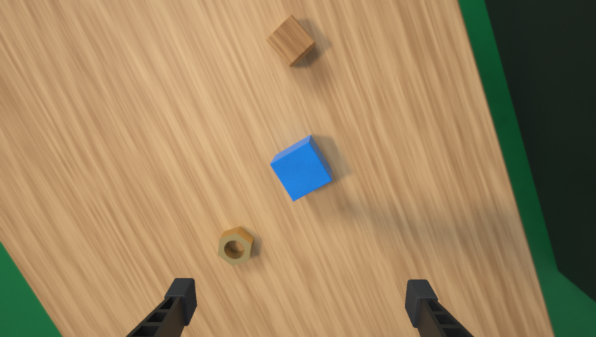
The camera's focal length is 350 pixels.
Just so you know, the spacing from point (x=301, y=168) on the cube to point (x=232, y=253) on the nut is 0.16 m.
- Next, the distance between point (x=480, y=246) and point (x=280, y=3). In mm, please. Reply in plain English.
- A straight line from point (x=480, y=246) to point (x=280, y=3) would be 371 mm long.
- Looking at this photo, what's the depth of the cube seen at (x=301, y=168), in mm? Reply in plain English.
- The camera is separated from the cube seen at (x=301, y=168) by 372 mm.
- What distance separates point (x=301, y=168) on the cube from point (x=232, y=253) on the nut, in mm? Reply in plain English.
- From point (x=301, y=168) on the cube to point (x=232, y=253) on the nut it is 160 mm.
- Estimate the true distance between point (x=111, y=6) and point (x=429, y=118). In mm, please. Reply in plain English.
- Measured in 3D, the distance from point (x=111, y=6) to point (x=429, y=118) is 380 mm.
